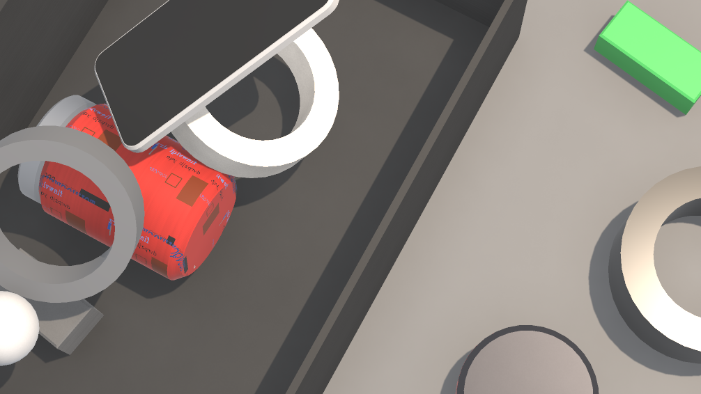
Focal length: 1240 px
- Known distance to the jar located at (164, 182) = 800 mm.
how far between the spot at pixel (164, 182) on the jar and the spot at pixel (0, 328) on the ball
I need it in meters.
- 0.135 m
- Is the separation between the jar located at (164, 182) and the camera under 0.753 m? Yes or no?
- No
